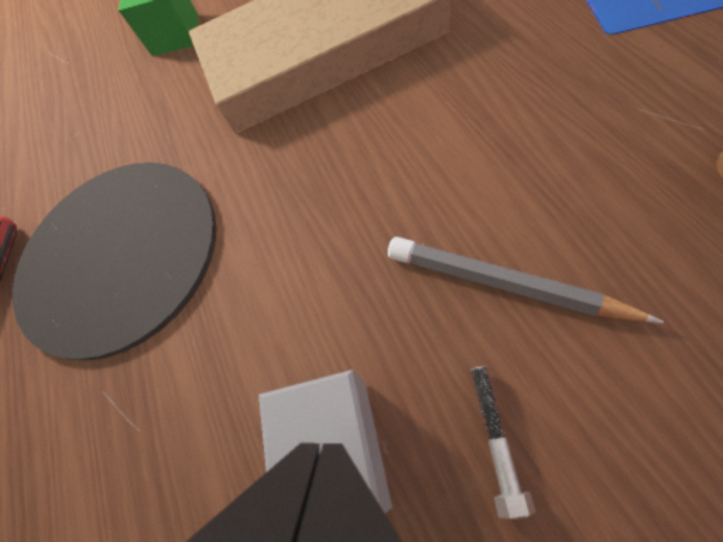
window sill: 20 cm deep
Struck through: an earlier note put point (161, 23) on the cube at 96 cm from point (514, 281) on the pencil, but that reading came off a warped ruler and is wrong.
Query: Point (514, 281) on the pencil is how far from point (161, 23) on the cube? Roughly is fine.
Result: About 25 cm, straight-line.
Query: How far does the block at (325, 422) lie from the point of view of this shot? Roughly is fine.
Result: The depth is 12 cm.
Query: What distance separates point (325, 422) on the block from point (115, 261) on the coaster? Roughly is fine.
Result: They're about 13 cm apart.
